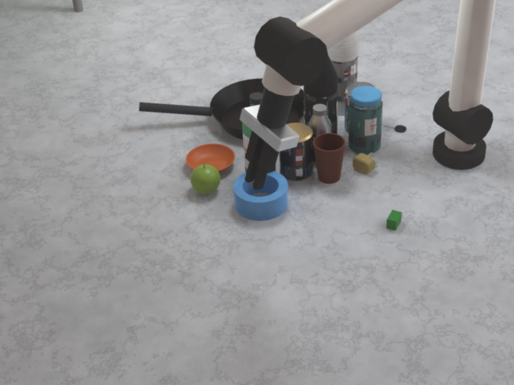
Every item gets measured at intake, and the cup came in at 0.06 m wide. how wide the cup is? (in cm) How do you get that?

Real size = 6.0 cm (your figure)
So the width is 6.0 cm.
